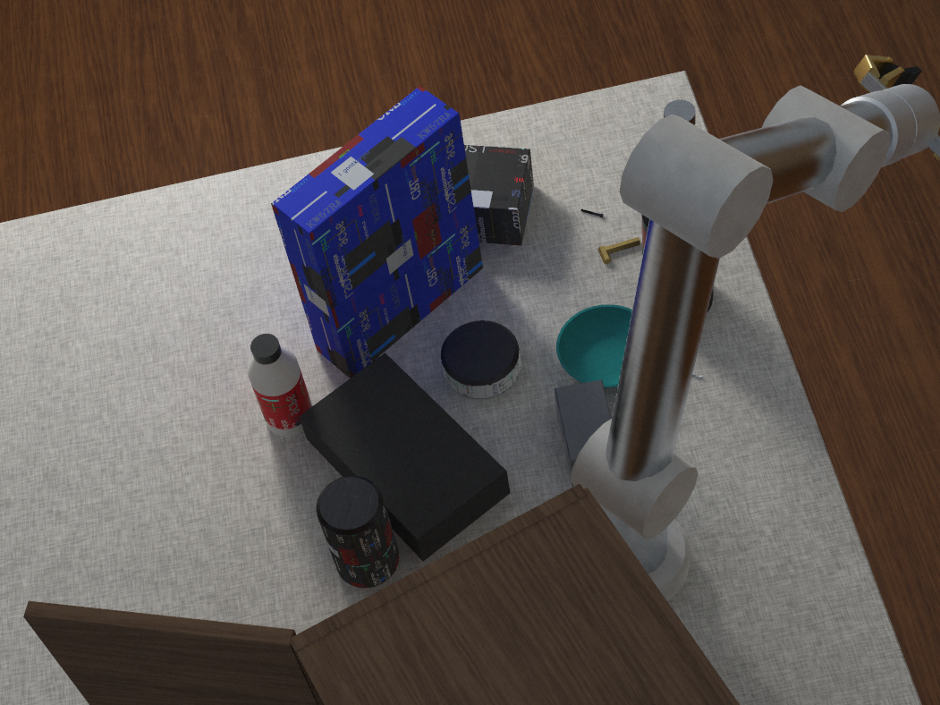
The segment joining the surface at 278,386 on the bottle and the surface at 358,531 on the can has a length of 0.21 metres.
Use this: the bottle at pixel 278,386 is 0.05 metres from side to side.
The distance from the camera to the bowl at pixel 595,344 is 1.74 metres.
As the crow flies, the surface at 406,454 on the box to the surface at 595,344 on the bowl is 0.24 metres.
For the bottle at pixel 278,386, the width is 0.05 metres.
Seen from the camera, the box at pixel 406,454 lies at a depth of 1.64 metres.
